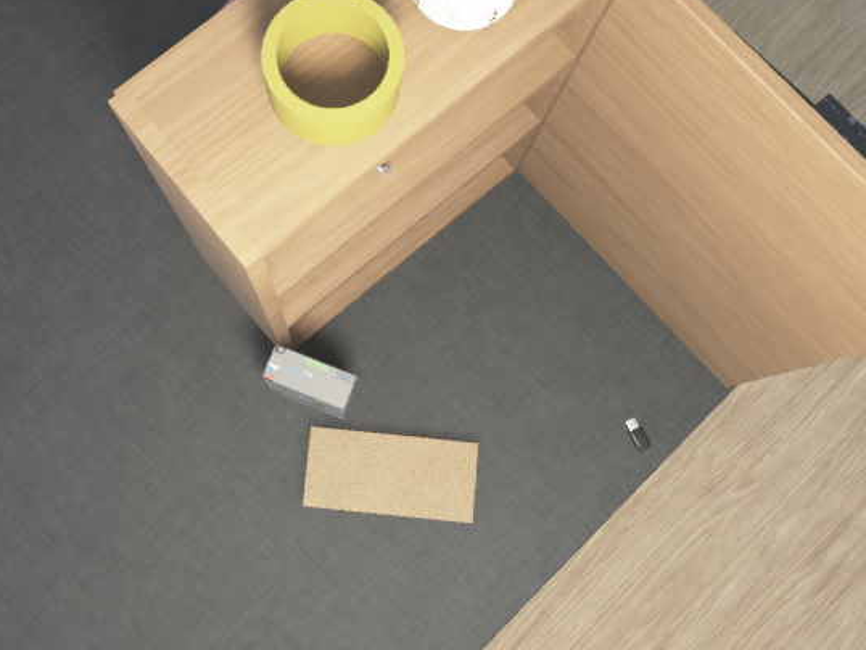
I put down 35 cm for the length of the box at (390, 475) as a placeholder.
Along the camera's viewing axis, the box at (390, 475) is 118.1 cm out.
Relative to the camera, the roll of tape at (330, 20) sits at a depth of 73 cm.
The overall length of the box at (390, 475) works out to 19 cm.
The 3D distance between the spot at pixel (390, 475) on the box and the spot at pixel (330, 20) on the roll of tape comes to 61.3 cm.
